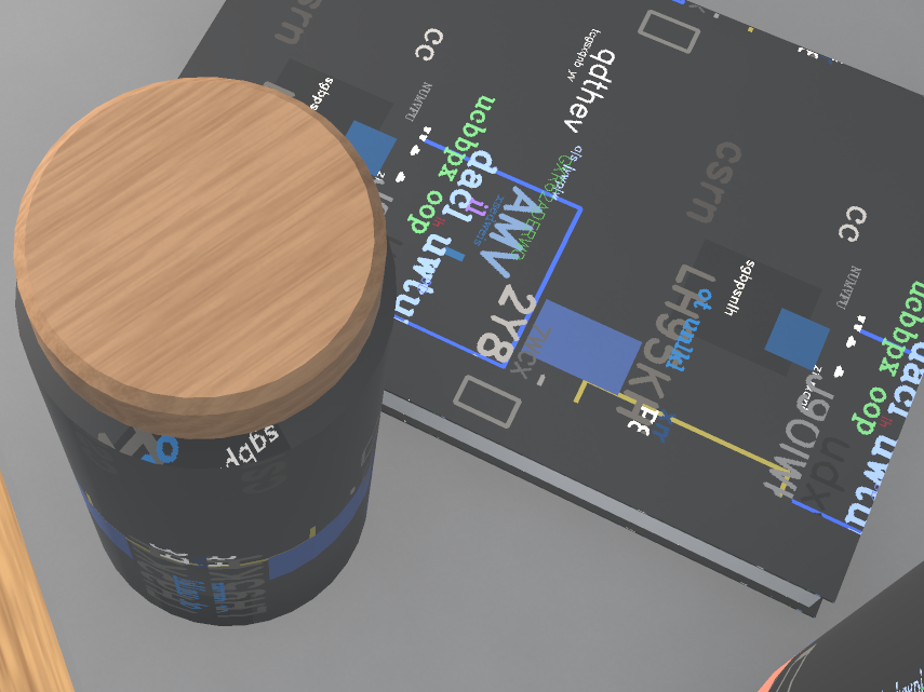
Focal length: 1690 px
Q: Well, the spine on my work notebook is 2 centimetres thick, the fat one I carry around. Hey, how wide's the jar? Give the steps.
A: Depth ~ 26.8 cm
Opposite edges: (28, 359), (389, 344)
Span in pixels = sqrt((389 - 28)**2 + (359 - 344)**2) = 361 px
Physical span = depth * span in pixels / focal length = 26.8 * 361 / 1690 = 5.7 cm
